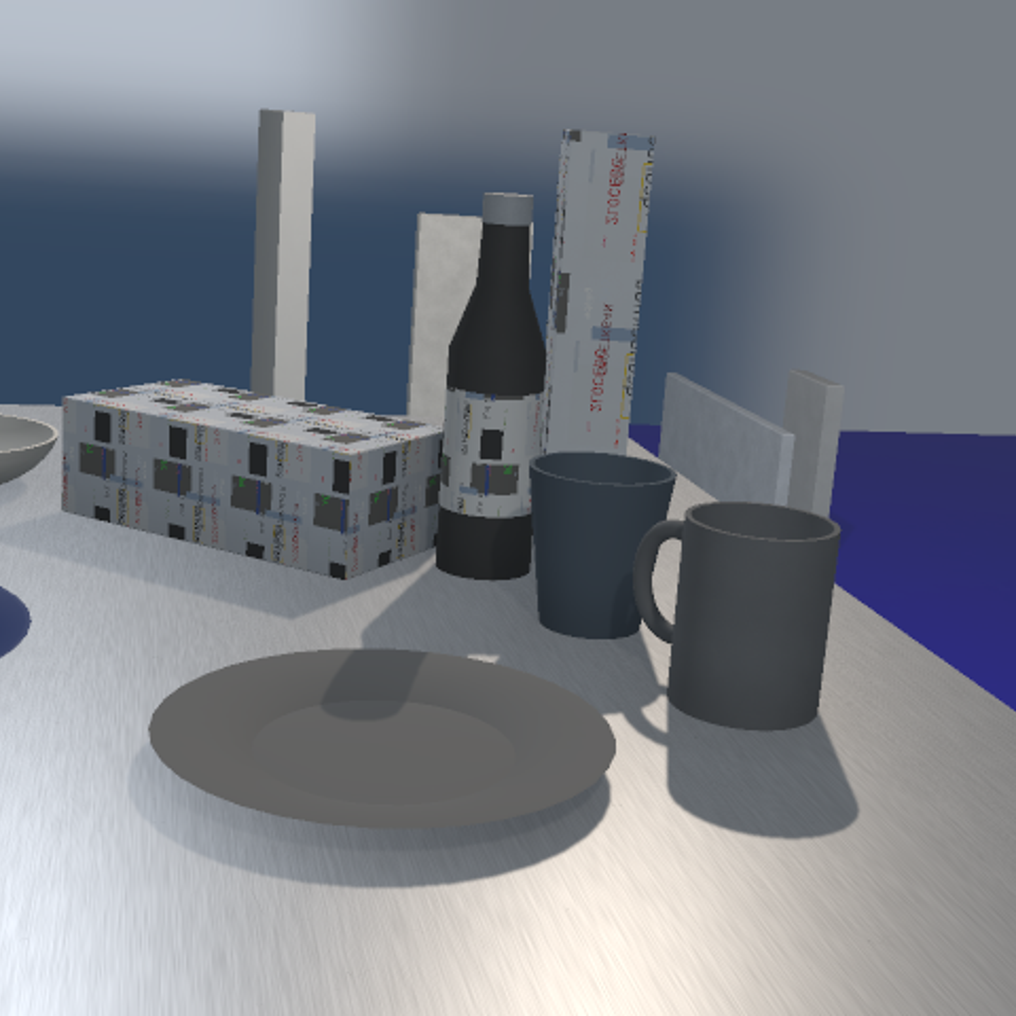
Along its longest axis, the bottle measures 23cm.
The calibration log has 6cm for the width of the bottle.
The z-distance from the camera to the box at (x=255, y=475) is 98cm.
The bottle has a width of 6cm.
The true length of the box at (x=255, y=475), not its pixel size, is 26cm.
